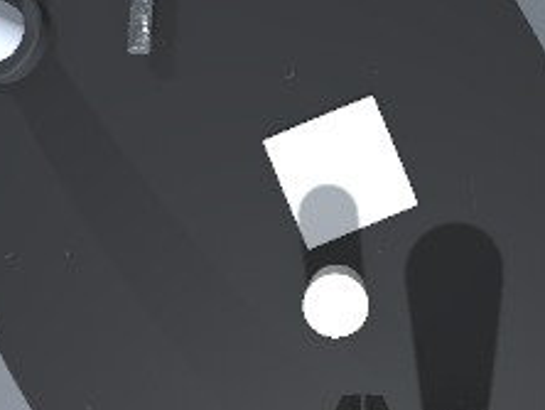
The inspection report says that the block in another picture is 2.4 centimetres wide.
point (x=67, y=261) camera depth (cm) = 44.4
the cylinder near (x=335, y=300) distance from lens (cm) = 36
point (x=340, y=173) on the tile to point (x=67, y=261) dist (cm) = 25.7
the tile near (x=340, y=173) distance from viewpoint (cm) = 40.5
